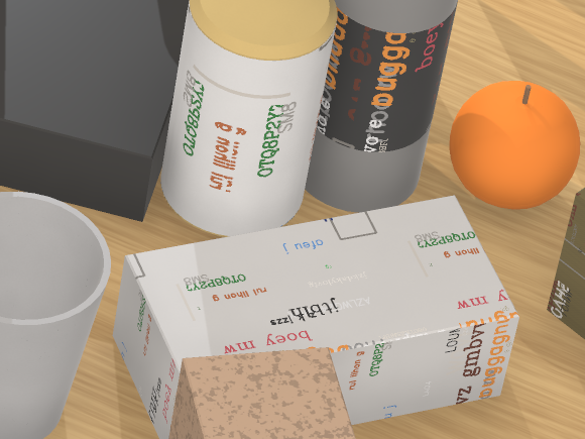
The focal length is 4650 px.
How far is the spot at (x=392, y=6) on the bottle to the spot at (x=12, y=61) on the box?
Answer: Around 0.6 ft.
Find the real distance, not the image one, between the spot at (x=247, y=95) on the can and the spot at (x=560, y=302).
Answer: Around 0.6 ft.
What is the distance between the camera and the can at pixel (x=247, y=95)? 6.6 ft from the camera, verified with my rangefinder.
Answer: 6.6 ft.
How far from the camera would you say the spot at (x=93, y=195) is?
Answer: Around 6.8 ft.
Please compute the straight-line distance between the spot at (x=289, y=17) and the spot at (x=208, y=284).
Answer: Around 0.4 ft.
